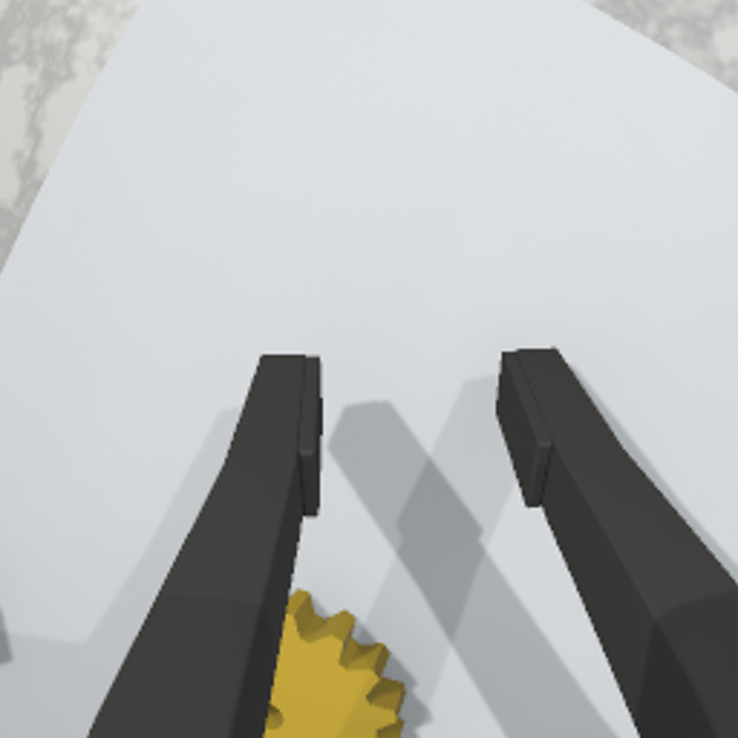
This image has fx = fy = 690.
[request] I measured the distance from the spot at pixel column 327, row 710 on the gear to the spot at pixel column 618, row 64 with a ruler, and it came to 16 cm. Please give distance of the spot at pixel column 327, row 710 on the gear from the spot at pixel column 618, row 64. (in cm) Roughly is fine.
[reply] 16 cm
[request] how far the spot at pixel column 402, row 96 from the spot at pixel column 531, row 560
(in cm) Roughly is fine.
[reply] 11 cm
